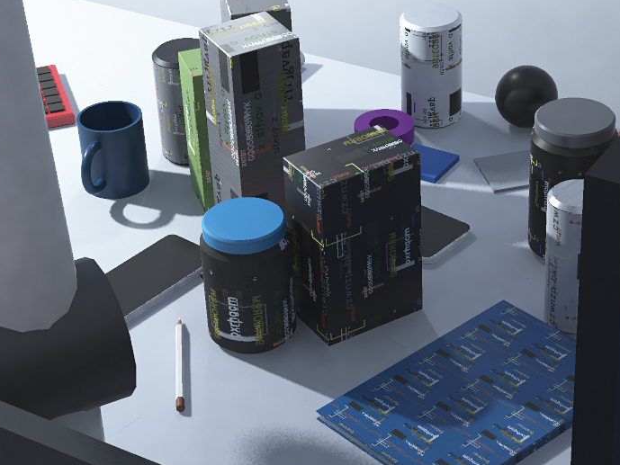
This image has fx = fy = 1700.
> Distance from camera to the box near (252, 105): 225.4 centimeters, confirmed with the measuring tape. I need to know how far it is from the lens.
225.4 centimeters
